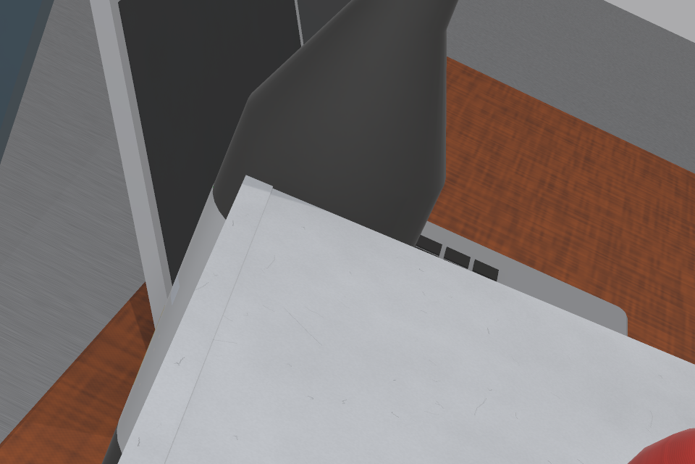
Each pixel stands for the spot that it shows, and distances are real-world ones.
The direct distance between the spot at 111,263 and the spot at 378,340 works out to 73.1 inches.
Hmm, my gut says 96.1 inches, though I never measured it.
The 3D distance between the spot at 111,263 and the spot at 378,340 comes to 73.1 inches.
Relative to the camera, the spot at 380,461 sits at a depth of 15 inches.
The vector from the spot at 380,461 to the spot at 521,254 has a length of 24.3 inches.
